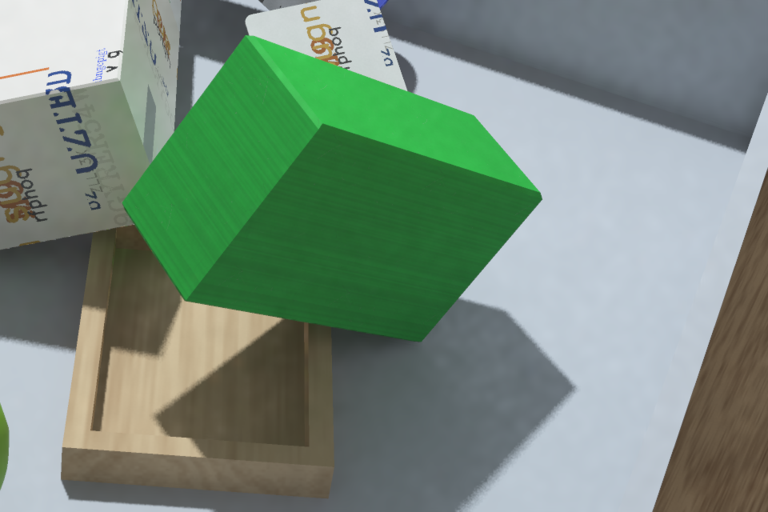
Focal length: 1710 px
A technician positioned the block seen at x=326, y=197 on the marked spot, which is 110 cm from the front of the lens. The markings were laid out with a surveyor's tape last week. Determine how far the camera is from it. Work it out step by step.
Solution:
Depth: about 110.0 cm (given)
So the depth is 110.0 cm.
